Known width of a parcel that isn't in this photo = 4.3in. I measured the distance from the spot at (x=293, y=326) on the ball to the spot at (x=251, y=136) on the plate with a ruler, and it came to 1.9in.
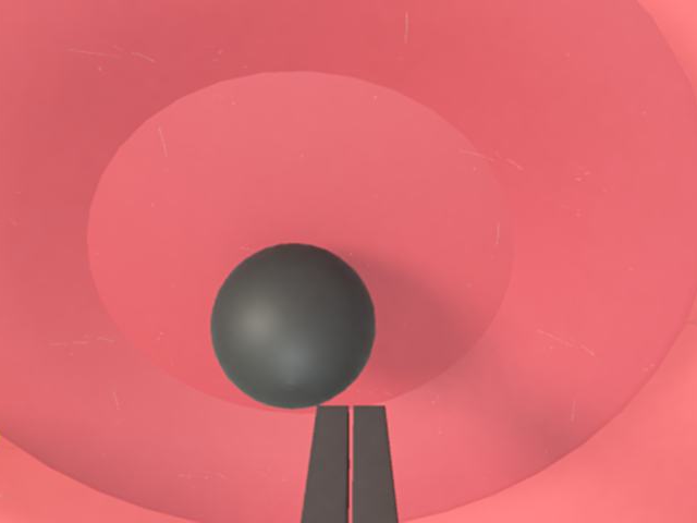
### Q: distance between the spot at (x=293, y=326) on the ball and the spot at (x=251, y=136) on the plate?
1.9in.

